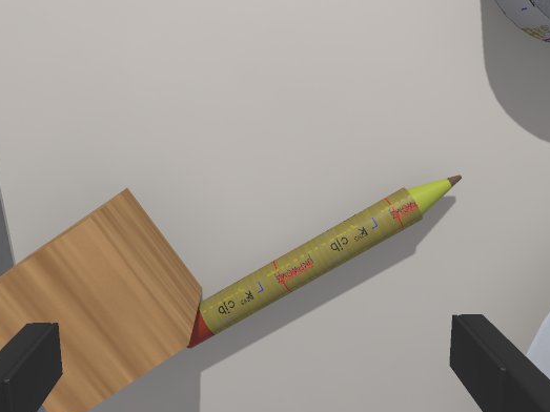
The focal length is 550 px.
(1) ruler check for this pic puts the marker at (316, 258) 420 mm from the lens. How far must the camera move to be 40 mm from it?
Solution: 380 mm
